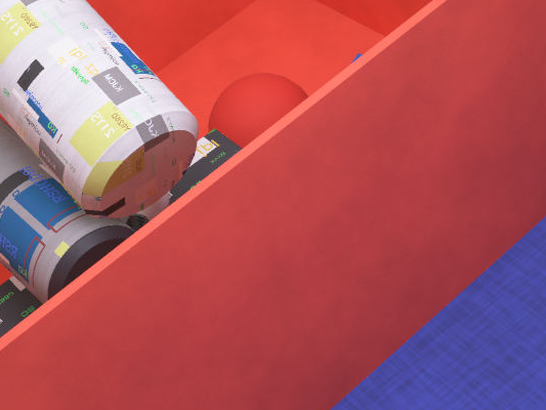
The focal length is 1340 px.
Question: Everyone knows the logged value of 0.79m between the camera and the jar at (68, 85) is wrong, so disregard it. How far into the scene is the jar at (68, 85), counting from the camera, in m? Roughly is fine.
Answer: 0.59m.

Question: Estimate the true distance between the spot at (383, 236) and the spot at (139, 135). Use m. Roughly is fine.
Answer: 0.13m.

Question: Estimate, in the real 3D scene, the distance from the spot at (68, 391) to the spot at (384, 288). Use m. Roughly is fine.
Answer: 0.17m.

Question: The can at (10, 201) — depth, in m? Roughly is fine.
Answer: 0.64m.

